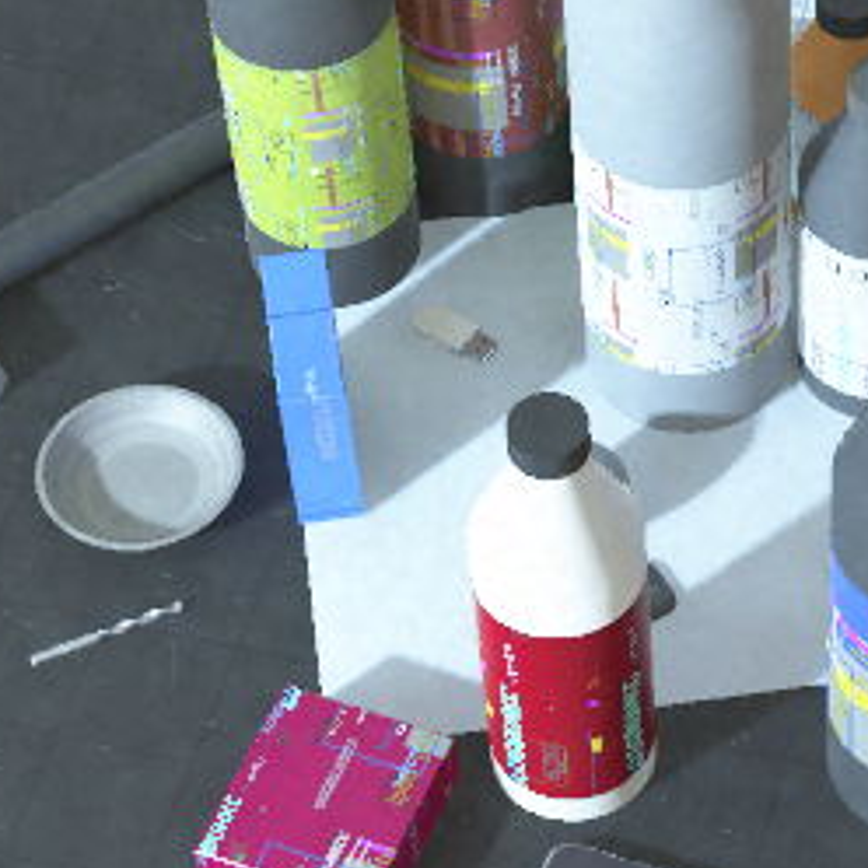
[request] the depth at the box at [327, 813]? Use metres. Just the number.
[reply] 1.48
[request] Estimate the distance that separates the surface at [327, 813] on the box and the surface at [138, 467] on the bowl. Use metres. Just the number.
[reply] 0.21
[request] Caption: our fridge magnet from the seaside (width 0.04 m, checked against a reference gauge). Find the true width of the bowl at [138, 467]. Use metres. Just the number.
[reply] 0.08
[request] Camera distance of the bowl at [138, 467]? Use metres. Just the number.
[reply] 1.61
